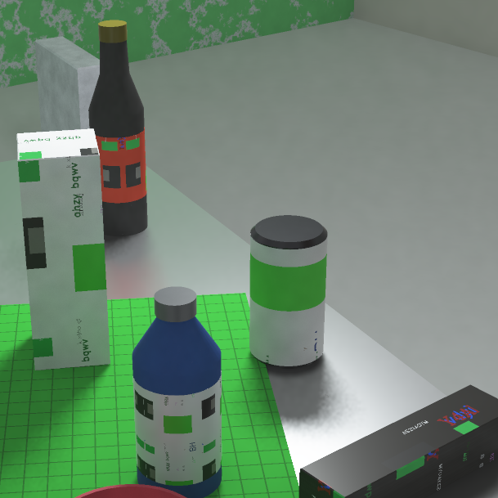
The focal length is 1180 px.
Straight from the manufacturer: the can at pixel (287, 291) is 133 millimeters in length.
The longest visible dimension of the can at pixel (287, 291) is 133 millimeters.
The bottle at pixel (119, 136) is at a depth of 1253 millimeters.
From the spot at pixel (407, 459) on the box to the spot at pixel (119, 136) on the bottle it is 546 millimeters.
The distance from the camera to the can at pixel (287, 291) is 995 millimeters.
